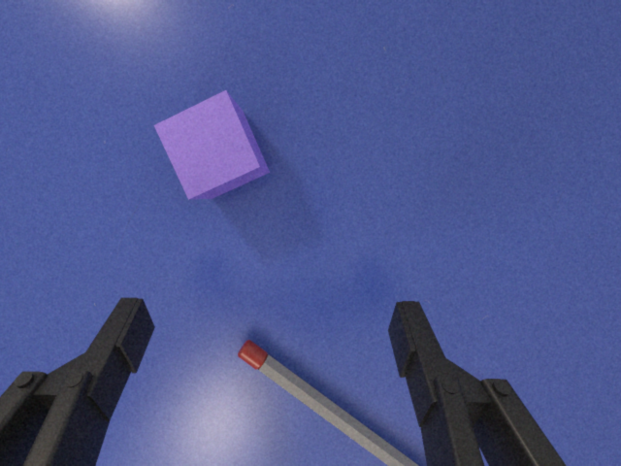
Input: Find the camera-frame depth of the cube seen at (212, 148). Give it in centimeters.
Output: Around 13.1 cm.
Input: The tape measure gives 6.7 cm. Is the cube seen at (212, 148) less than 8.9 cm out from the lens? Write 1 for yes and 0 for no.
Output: 1
